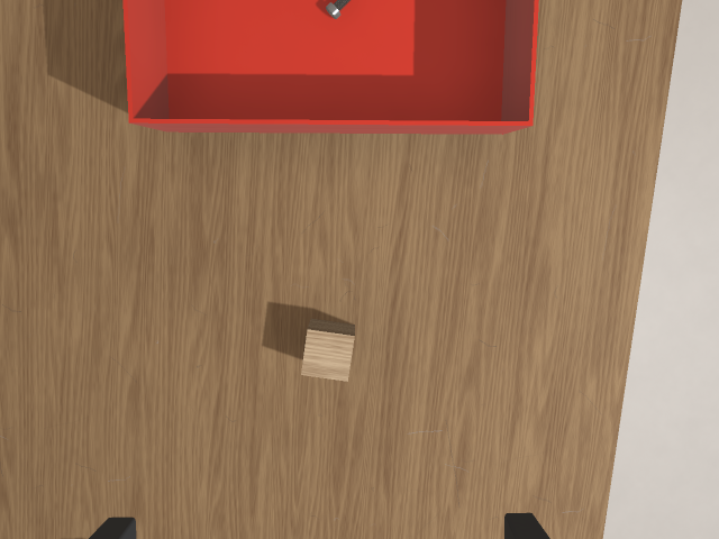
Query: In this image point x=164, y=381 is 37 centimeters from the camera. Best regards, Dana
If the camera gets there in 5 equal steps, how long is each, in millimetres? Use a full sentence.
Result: That comes to 74 mm.
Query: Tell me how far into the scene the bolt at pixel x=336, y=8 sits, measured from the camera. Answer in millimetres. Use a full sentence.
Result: The distance between the lens and the bolt at pixel x=336, y=8 is 328 mm.
